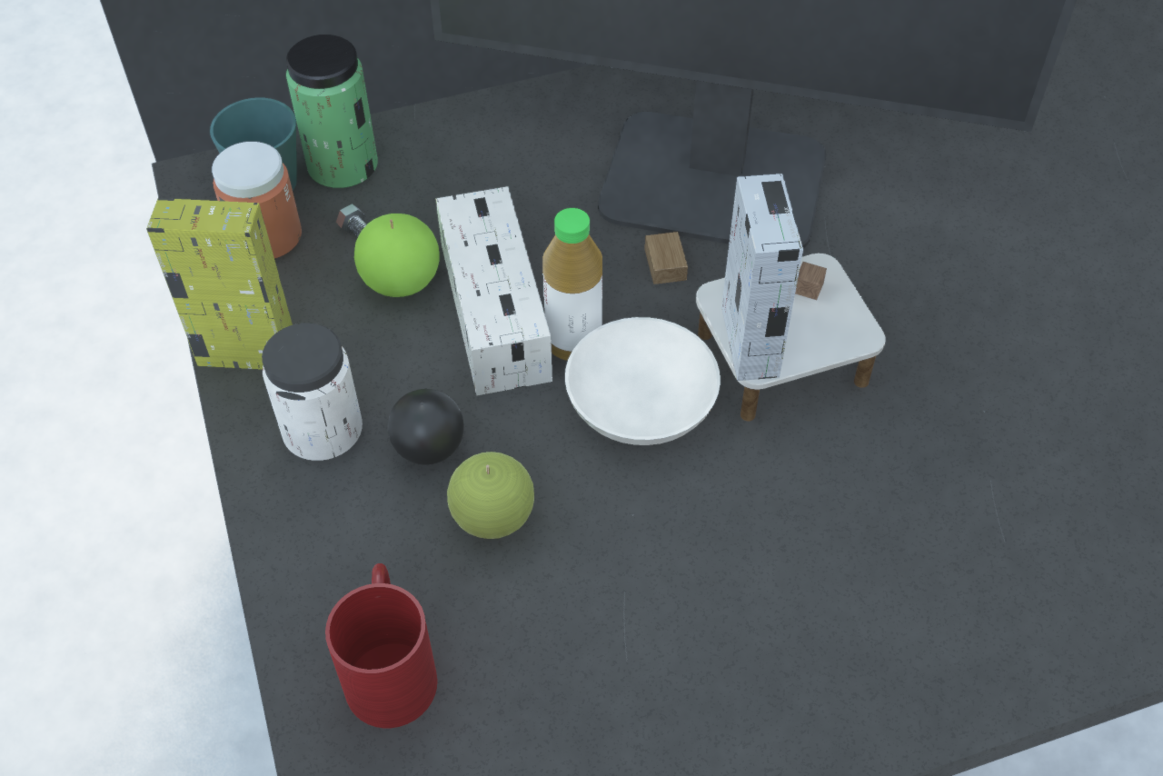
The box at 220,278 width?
96 mm
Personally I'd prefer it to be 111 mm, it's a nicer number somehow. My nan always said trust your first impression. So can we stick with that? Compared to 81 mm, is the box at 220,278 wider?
Yes
